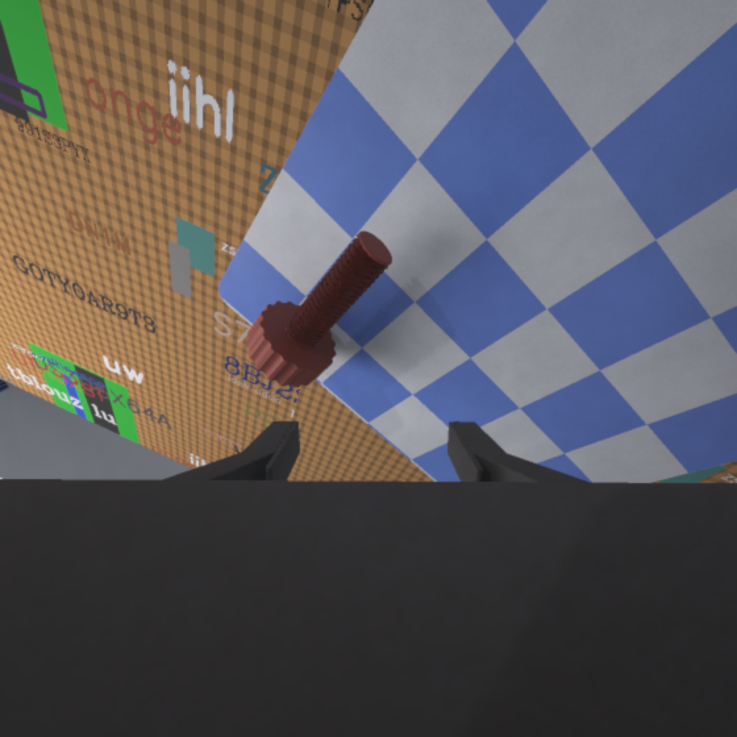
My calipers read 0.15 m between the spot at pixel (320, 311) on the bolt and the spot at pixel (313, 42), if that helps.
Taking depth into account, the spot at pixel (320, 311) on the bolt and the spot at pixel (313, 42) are 0.15 m apart.
